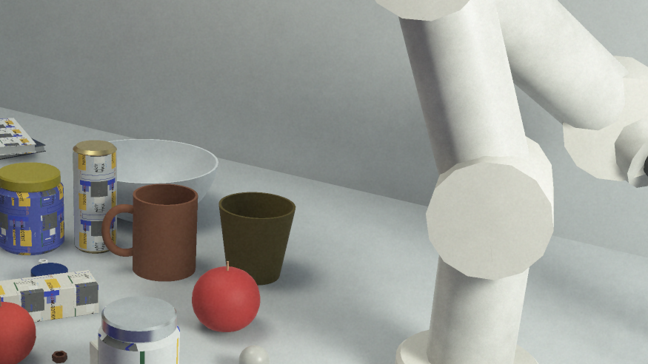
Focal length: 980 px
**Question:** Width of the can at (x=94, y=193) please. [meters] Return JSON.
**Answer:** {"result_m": 0.052}

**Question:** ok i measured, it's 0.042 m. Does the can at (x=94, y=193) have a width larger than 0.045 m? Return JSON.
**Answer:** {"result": false}

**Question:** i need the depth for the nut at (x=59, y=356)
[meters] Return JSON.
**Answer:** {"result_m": 0.783}

